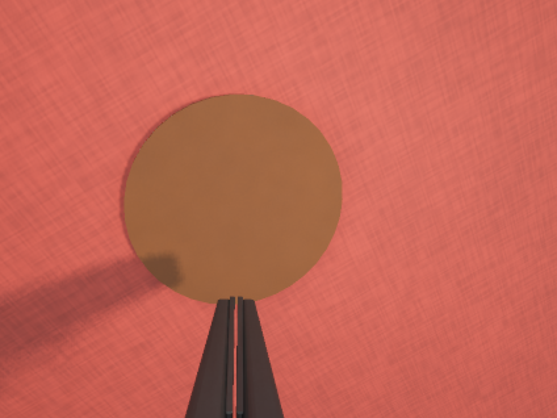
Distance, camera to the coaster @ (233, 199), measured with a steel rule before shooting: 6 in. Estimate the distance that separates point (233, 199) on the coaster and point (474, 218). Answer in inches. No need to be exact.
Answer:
5 in
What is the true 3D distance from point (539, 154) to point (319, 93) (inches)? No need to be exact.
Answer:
5 in
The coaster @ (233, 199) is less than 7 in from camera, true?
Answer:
Yes
